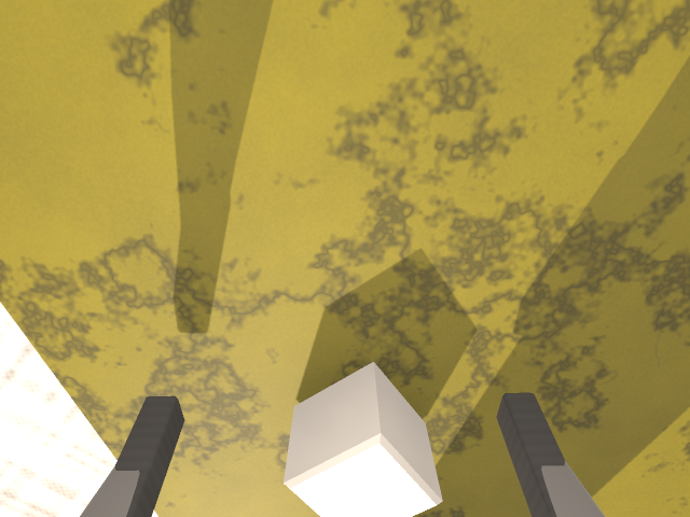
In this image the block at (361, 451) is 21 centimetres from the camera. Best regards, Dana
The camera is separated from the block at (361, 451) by 21 centimetres.
